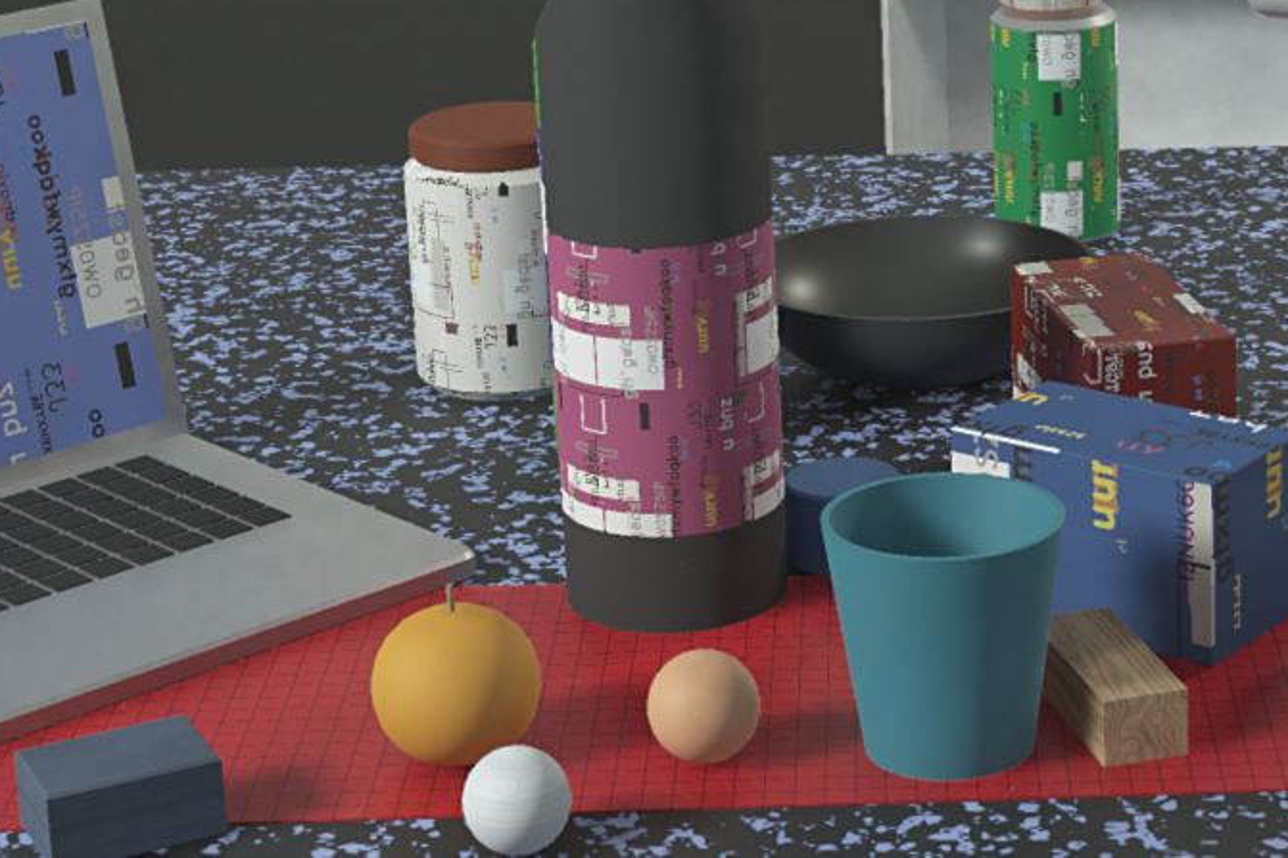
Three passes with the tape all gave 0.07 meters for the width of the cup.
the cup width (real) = 0.07 meters
